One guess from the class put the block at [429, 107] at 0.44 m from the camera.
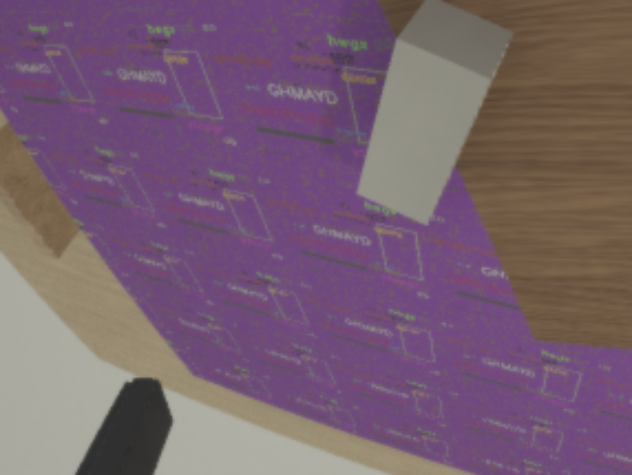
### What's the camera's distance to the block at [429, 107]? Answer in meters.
0.319 m.

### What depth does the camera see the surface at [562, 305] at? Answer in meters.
0.468 m.

